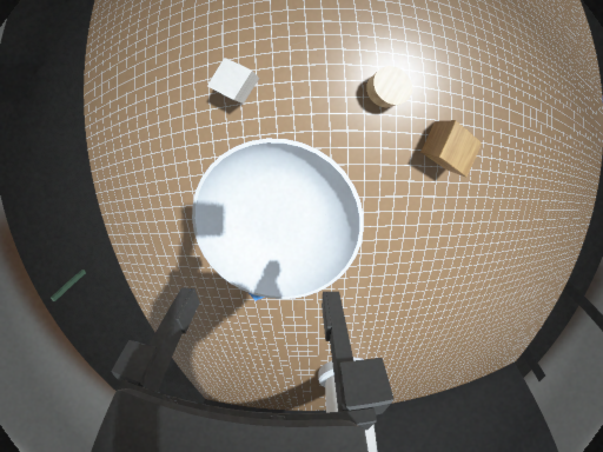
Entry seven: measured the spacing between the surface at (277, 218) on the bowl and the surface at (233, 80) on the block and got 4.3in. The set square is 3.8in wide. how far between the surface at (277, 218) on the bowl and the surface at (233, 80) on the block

4.3in

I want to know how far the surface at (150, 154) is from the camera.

About 6.4in

